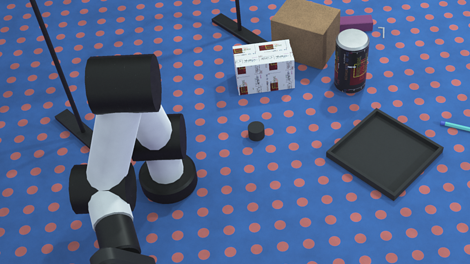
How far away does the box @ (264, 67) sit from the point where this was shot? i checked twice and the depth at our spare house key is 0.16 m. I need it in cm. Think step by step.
Actual size ≈ 11.9 cm
Endpoints: (235, 70), (294, 63)
Apparent size = √((294 - 235)² + (70 - 63)²) = 59 px
Focal length ≈ 650 px
Depth = focal length · actual size / apparent size = 650 · 11.9 / 59 = 131.1 cm
